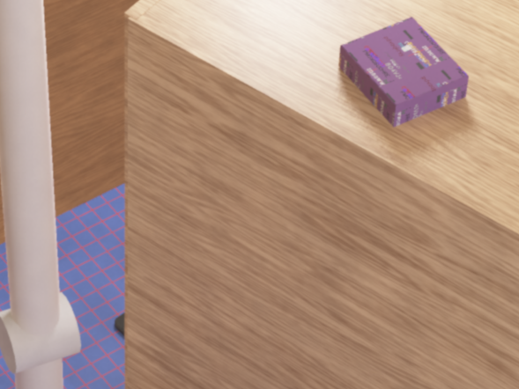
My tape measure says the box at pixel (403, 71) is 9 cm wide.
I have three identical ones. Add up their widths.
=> 27 cm
